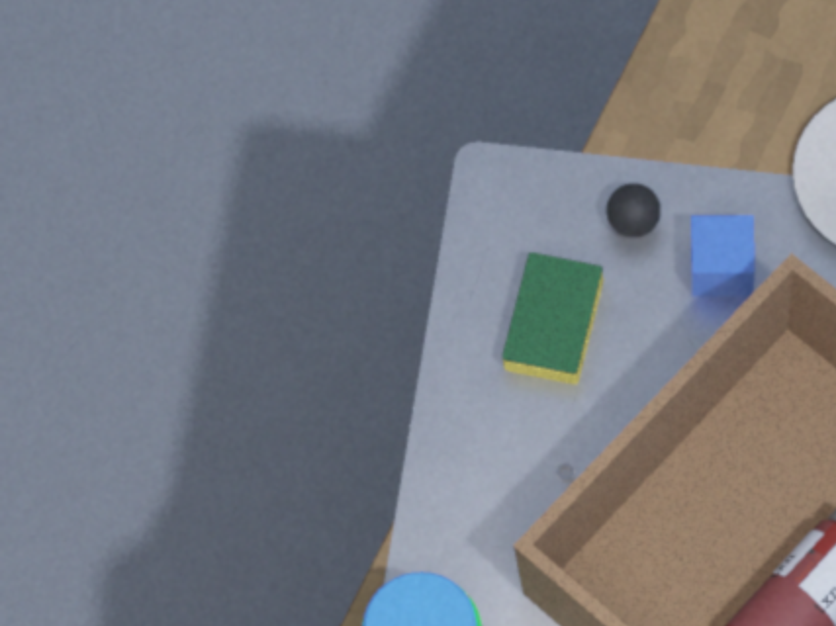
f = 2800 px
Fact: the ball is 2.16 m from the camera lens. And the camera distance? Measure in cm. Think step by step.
Distance = 216.0 cm (given)
No estimate is needed, so the answer is 216.0 cm.
